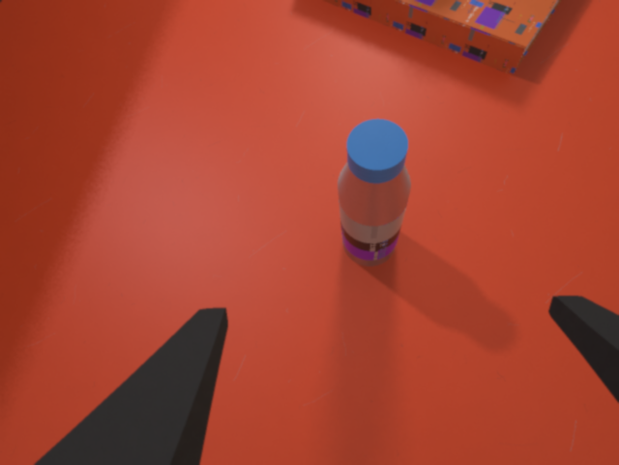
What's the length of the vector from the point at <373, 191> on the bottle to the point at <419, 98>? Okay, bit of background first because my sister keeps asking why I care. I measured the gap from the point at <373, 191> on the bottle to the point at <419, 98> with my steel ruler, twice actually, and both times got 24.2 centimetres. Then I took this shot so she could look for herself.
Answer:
24.2 centimetres.
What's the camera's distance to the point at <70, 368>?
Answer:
Approximately 37.4 centimetres.
